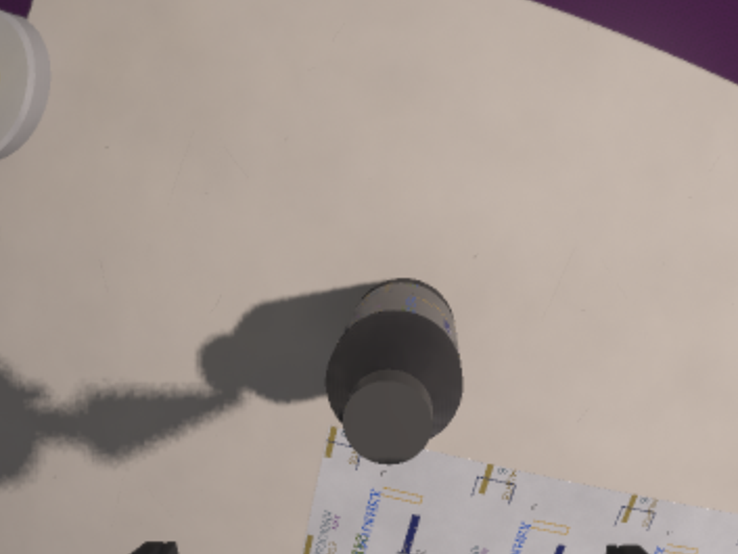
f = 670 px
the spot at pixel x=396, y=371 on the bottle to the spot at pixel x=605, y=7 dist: 1142 mm
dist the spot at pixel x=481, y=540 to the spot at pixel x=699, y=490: 135 mm
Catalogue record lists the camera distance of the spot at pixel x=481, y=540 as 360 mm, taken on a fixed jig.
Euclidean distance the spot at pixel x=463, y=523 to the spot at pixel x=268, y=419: 125 mm
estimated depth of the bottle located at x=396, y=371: 223 mm
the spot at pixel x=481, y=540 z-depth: 360 mm
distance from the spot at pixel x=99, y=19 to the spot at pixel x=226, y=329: 187 mm
